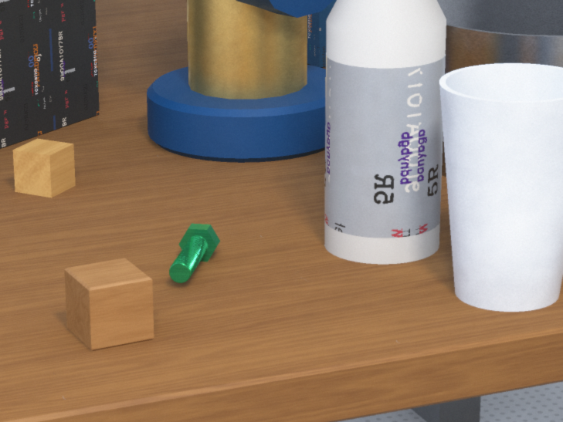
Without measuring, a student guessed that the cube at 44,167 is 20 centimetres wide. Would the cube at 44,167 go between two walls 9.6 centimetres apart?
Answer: Yes.
